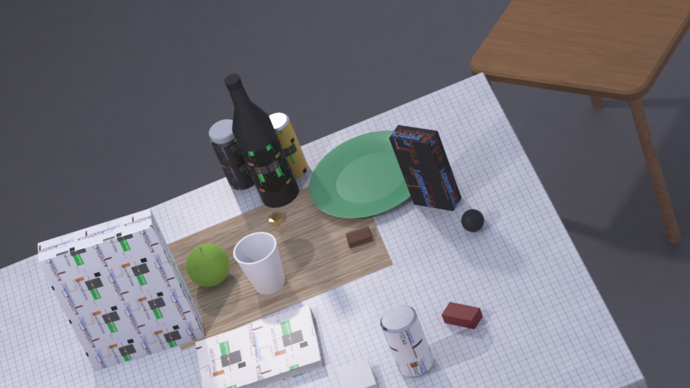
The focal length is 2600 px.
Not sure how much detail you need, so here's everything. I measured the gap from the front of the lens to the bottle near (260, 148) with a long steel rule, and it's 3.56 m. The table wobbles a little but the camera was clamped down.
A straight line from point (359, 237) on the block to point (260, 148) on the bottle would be 0.19 m long.
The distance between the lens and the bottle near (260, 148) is 3.56 m.
